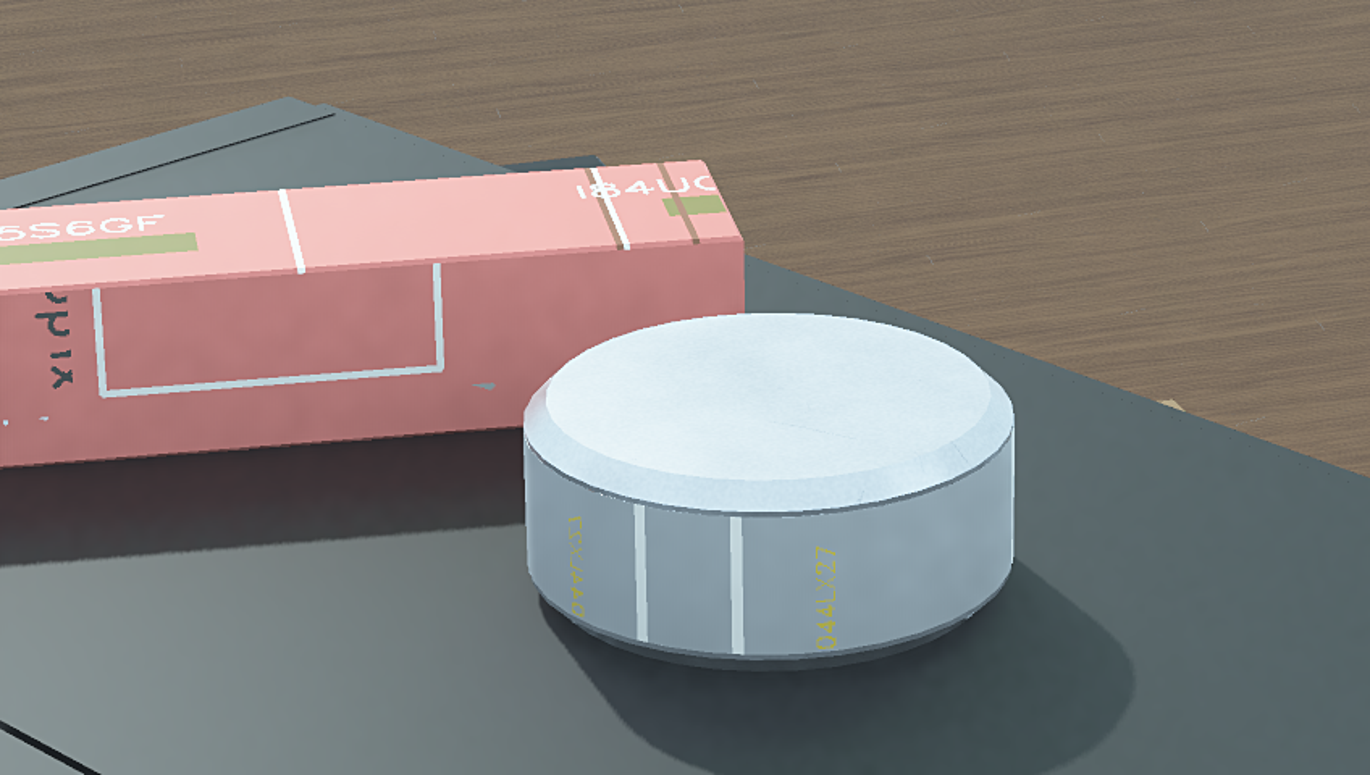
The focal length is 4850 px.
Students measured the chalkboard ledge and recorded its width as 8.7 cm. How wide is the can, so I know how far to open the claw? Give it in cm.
Probably around 8.4 cm.
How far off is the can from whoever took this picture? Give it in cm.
Its depth is about 80.3 cm.
